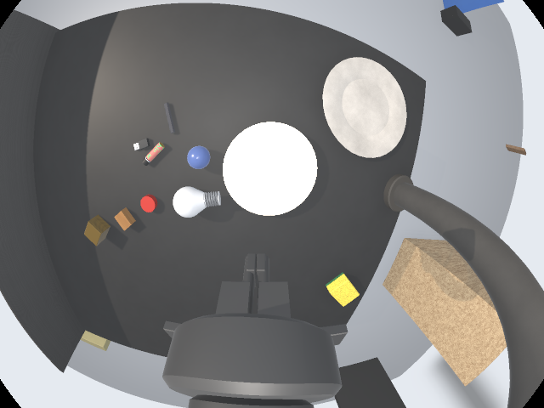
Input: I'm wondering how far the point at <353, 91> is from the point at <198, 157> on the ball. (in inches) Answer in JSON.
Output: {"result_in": 12.4}
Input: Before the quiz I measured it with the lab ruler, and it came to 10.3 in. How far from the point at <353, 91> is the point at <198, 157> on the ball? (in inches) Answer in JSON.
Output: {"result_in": 10.3}
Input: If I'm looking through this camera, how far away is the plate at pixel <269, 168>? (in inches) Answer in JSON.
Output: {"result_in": 11.7}
